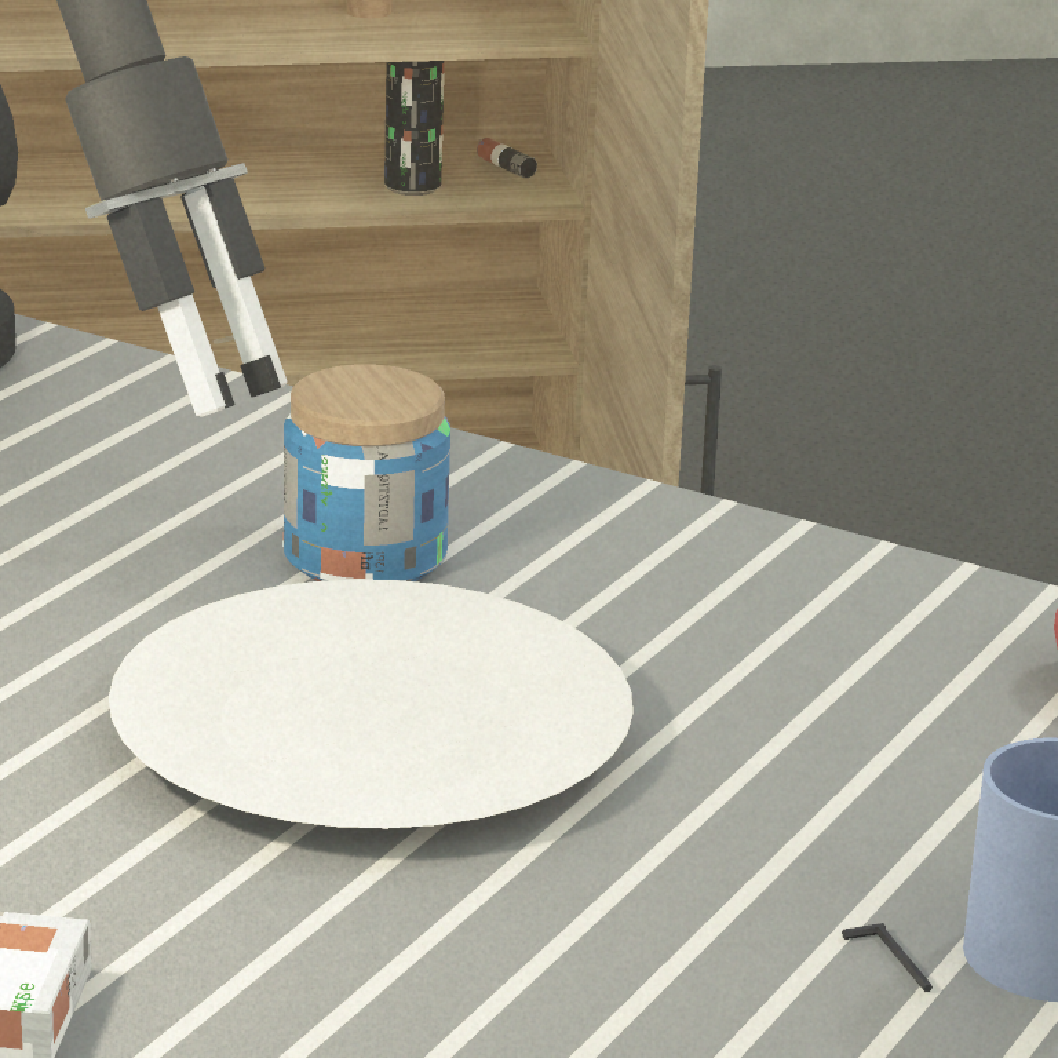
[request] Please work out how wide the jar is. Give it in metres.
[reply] 0.09 metres
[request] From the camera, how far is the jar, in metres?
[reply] 1.59 metres
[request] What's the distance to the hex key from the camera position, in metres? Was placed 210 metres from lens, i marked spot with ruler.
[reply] I think there's been a mix-up: it looks like 1.3 metres, not 210 metres.
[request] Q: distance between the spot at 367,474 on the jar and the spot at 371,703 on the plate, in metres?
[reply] 0.14 metres
